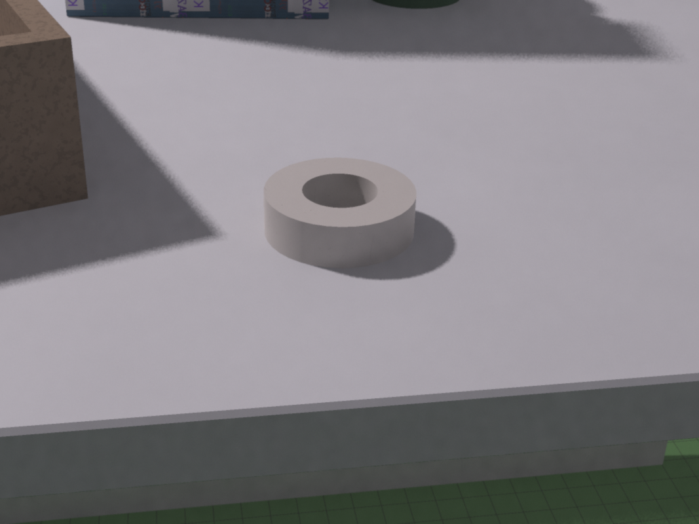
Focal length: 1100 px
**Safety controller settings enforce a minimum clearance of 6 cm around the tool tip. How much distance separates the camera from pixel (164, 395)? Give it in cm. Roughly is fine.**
37

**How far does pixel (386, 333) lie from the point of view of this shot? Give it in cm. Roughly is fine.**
40

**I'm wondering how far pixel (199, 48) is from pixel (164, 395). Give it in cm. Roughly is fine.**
34

